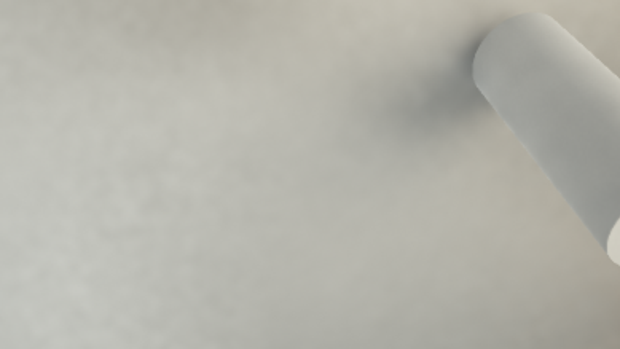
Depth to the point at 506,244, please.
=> ~26.6 centimetres
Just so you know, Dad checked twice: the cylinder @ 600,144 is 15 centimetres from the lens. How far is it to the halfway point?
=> 7.5 centimetres
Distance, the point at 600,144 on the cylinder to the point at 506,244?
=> ~11.9 centimetres
